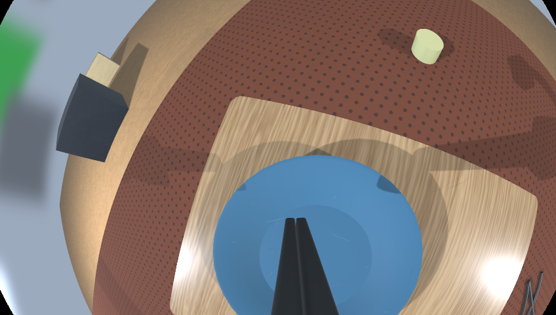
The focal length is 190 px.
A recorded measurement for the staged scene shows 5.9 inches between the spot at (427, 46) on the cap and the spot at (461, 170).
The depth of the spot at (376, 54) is 7.9 inches.
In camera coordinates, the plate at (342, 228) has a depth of 6.8 inches.
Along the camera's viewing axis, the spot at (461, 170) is 5.7 inches out.
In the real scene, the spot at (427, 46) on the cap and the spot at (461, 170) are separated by 5.9 inches, point to point.
